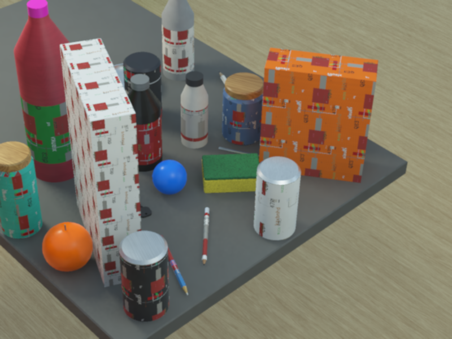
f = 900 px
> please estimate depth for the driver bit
1.57 metres
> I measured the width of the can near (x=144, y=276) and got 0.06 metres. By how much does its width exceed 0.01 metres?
0.05 metres
